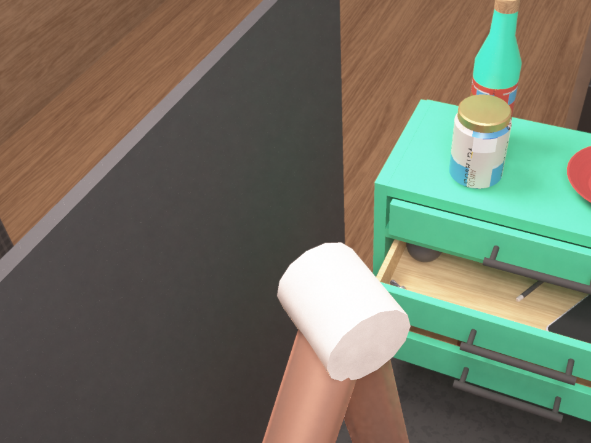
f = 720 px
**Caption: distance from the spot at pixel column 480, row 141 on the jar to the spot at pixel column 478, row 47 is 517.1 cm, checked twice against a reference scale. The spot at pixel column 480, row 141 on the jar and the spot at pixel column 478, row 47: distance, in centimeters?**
517.1 cm.

